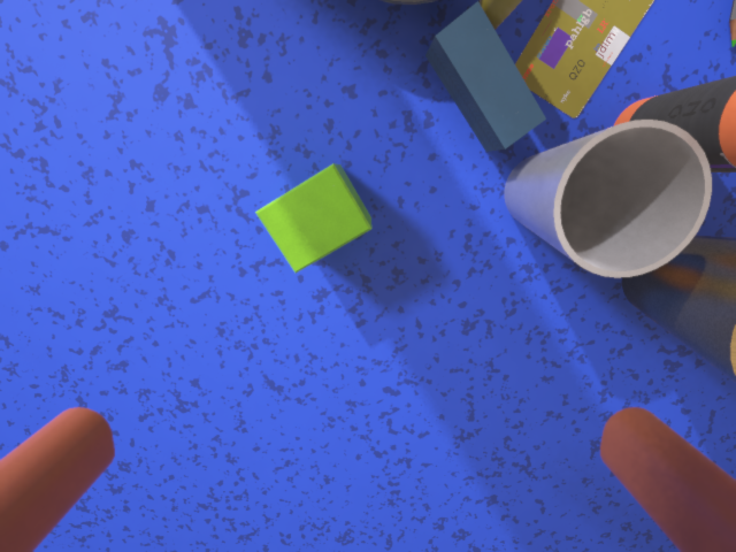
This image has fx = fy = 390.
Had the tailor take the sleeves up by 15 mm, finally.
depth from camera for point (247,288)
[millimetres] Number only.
288
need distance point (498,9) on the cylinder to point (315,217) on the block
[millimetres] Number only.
144
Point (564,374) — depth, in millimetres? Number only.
308
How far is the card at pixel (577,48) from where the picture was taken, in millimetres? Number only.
246
